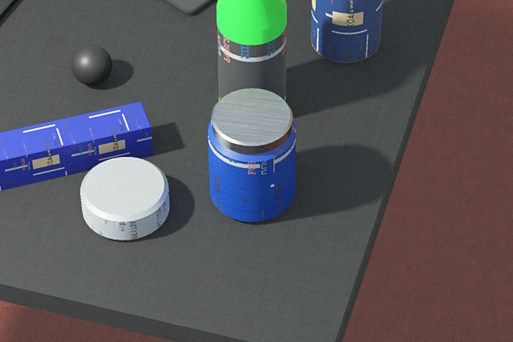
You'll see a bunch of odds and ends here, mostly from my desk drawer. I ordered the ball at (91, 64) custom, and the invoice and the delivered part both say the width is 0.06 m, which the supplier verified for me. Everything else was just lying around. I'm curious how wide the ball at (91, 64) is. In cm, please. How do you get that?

Real span = 6.0 cm (given)
No estimate is needed, so the answer is 6.0 cm.
